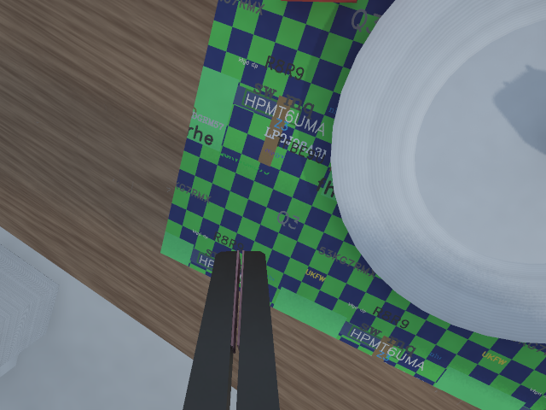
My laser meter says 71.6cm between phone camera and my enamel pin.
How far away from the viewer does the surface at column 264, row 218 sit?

28.6cm

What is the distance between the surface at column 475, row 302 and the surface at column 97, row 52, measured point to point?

35.7cm

